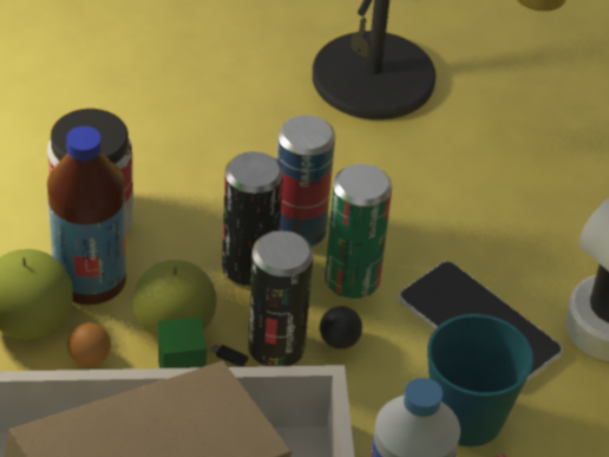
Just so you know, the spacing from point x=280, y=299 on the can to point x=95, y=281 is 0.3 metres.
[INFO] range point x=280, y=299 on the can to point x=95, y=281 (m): 0.3
